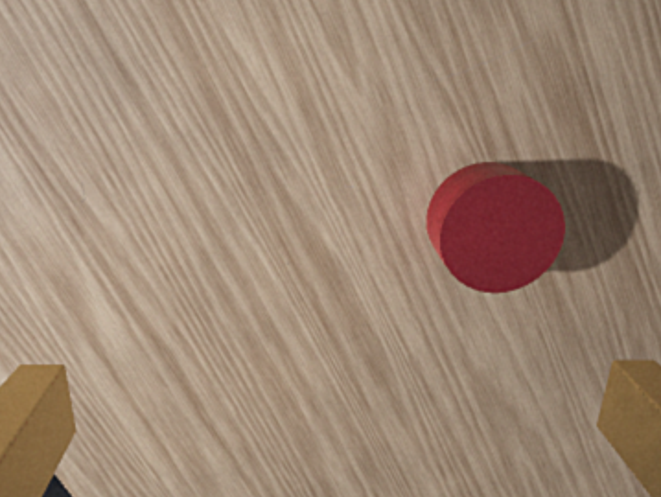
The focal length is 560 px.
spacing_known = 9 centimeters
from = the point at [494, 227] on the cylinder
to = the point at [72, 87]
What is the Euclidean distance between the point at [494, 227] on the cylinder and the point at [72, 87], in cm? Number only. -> 9
